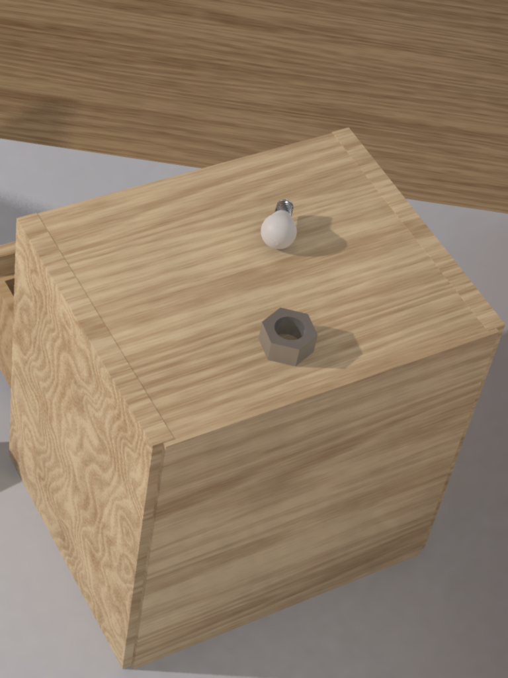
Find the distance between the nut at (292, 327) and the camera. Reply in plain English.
The nut at (292, 327) sits 109.3 centimeters from the camera.

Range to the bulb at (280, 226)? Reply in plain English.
Measured from the camera, the bulb at (280, 226) is 113.1 centimeters away.

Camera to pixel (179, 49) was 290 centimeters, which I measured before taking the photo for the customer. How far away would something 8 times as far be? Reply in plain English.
Going by the figure you gave, it's 2320 centimeters.

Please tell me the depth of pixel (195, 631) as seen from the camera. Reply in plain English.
The distance between the lens and pixel (195, 631) is 122.9 centimeters.

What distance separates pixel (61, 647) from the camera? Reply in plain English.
The depth of pixel (61, 647) is 122.8 centimeters.

